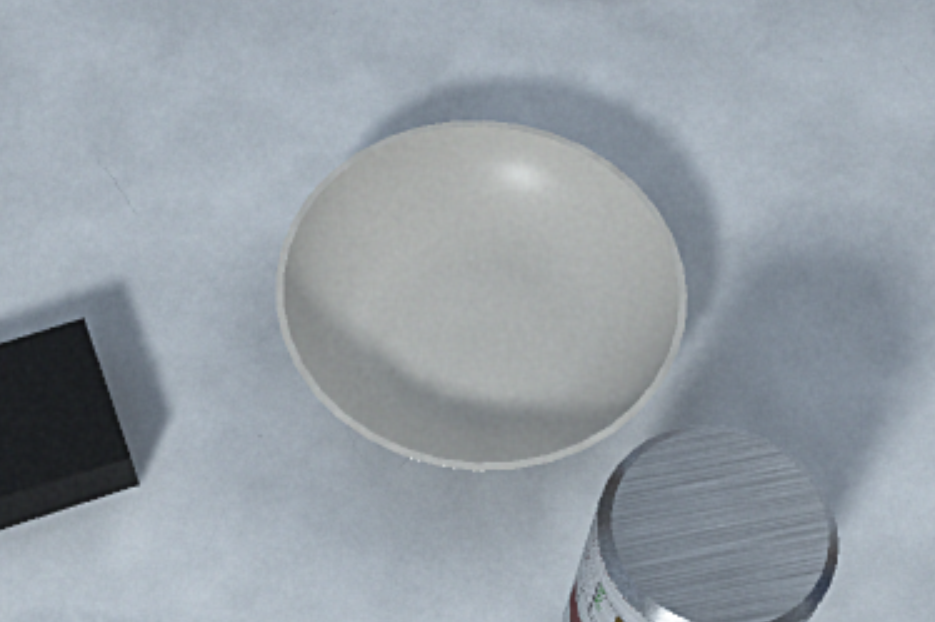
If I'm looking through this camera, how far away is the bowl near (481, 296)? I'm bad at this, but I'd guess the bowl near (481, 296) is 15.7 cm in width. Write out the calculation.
Real size ≈ 15.7 cm
Endpoints: (276, 294), (686, 294)
Size in the image = 686 − 276 = 410 px
Focal length ≈ 1590 px
Depth = focal length × real size / size in the image = 1590 × 15.7 / 410 = 60.9 cm
